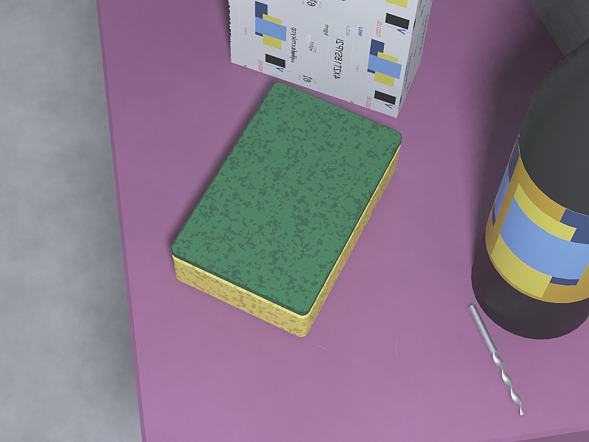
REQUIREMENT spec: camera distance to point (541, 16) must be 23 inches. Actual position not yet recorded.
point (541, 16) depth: 24 inches
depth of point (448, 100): 23 inches
